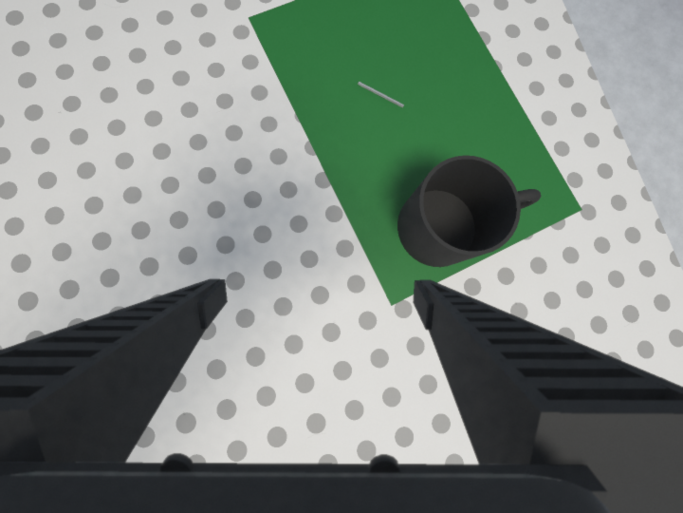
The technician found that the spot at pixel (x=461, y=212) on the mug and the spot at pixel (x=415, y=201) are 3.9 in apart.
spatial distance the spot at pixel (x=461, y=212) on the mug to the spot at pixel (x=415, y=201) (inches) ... 3.9
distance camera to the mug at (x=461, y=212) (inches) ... 14.4
